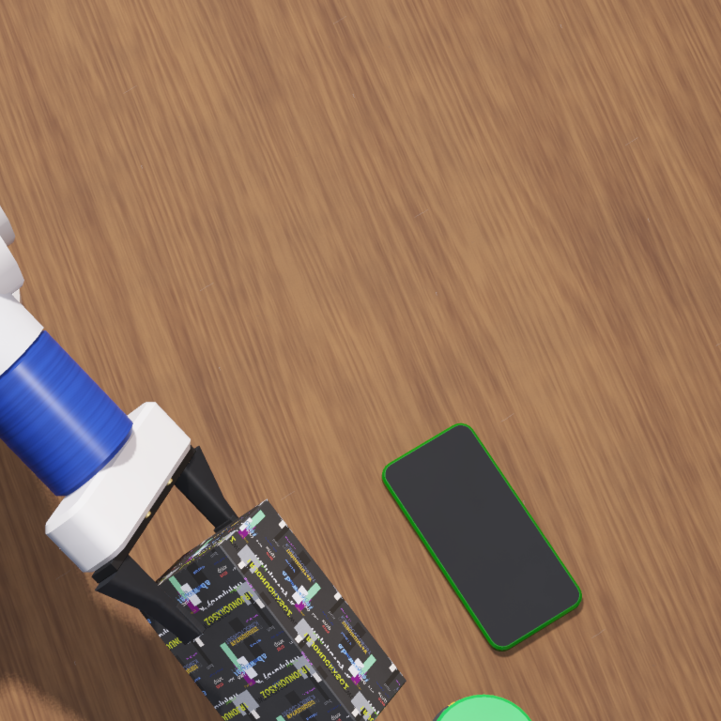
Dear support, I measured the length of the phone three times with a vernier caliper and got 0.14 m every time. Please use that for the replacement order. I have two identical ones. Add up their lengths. It works out to 0.28 m.
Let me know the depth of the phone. 1.61 m.
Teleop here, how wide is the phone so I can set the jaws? 0.07 m
